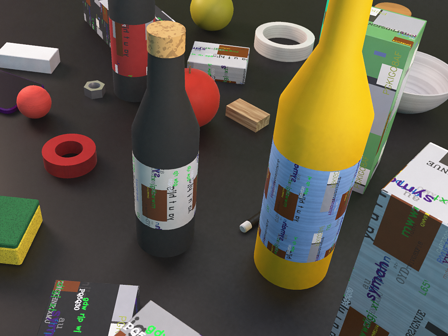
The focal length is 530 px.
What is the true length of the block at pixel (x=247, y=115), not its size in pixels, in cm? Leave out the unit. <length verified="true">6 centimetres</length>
6
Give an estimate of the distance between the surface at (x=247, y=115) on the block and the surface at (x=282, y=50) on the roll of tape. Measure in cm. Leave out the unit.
19.9
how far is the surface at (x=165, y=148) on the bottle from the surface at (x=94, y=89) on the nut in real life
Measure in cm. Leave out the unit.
33.5
